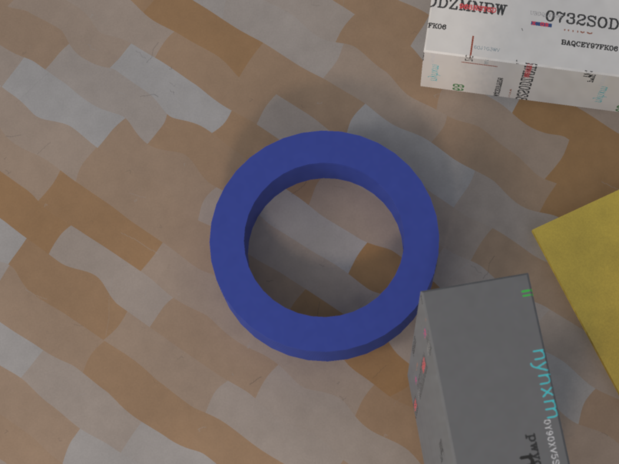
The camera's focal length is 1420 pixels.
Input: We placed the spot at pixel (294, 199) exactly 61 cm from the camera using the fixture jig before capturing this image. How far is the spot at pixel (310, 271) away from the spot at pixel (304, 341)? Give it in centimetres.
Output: roughly 4 cm
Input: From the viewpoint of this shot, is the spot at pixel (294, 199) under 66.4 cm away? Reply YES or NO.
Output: YES
